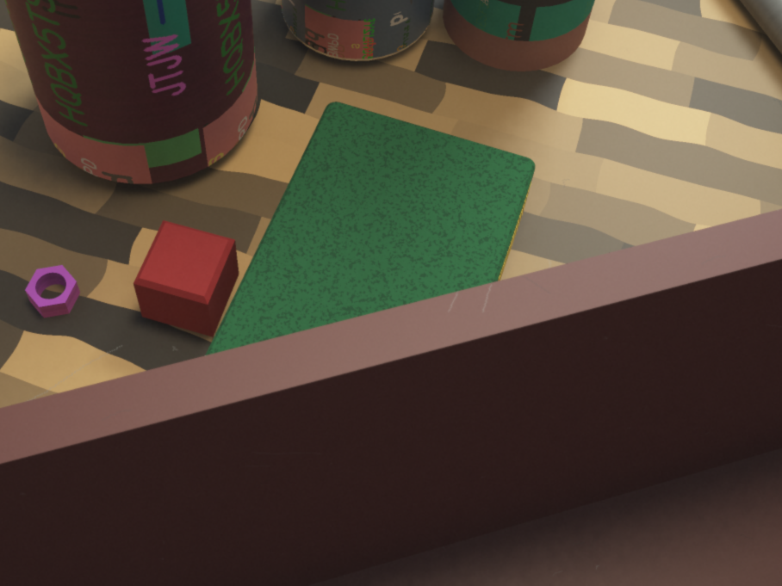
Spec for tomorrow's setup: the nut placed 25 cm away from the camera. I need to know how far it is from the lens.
Approx. 32.9 cm
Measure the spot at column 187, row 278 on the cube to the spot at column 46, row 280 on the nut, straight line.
Approx. 4.9 cm
